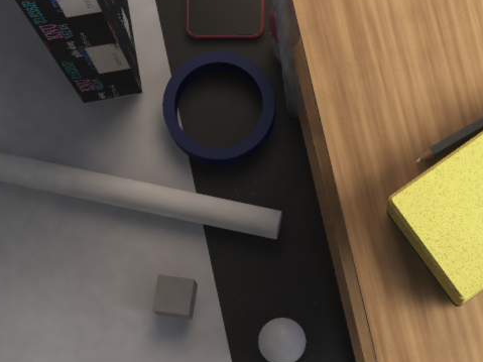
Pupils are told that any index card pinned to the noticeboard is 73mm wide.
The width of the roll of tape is 94mm.
